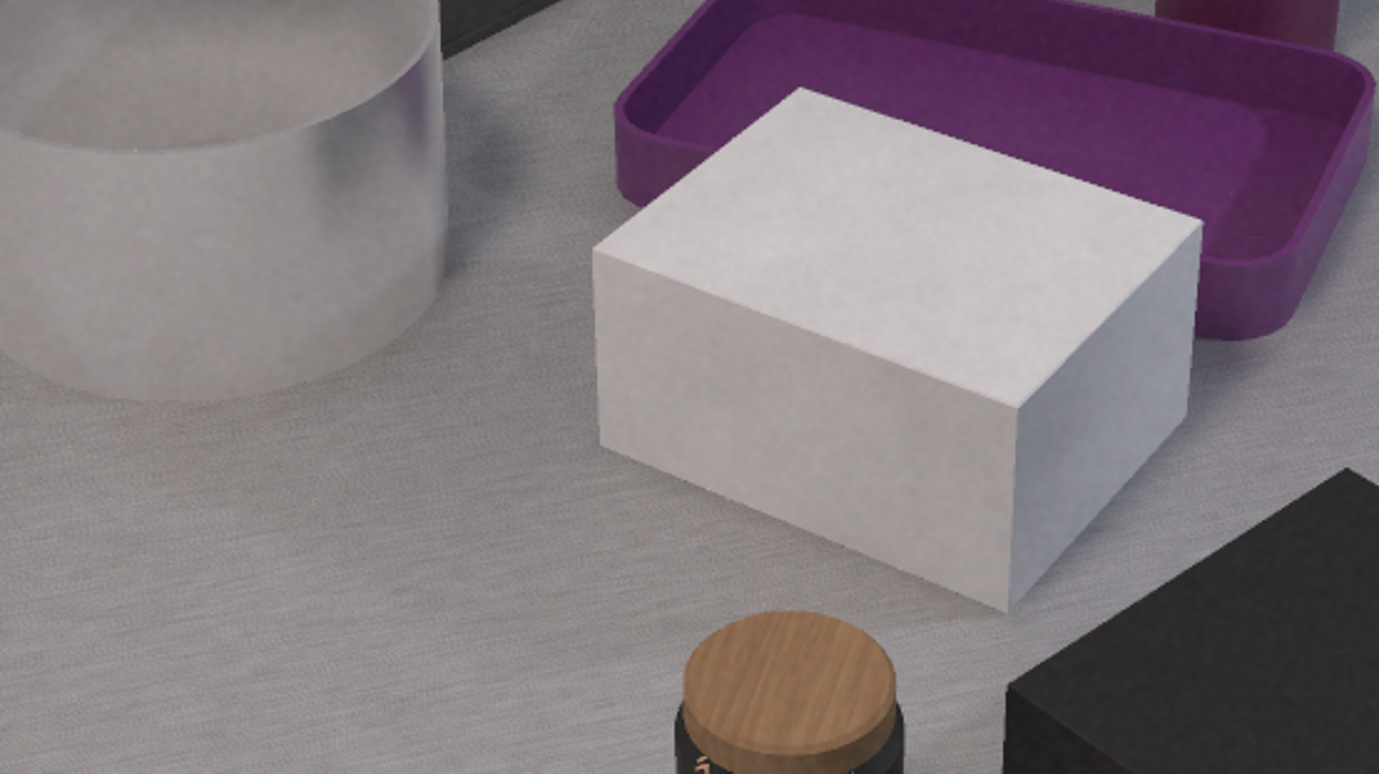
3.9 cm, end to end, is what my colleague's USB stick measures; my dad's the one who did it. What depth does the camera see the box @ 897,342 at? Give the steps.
Real size ≈ 22.9 cm
Opposite edges: (593, 247), (1165, 436)
Apparent size = √((1165 - 593)² + (436 - 247)²) = 602 px
Focal length ≈ 3000 px
Distance = focal length × real size / apparent size = 3000 × 22.9 / 602 = 114.1 cm
